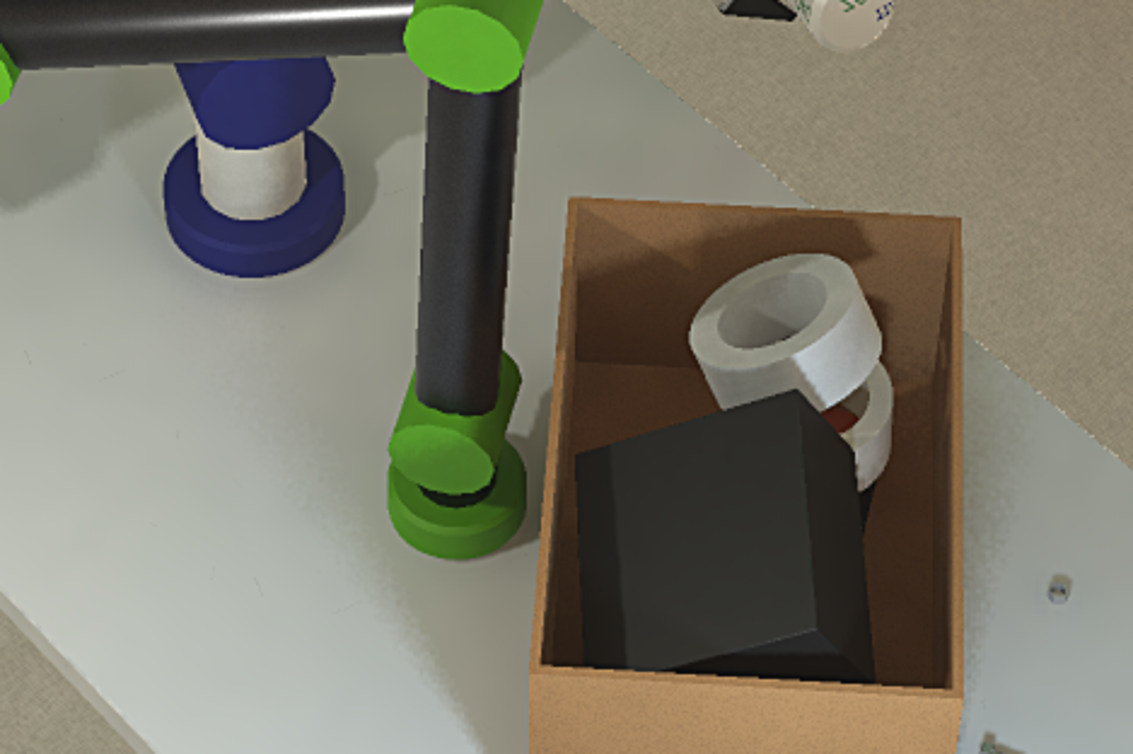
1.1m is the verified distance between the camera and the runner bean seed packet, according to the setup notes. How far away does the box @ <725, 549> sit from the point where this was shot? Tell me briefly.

About 2.43m from the camera.

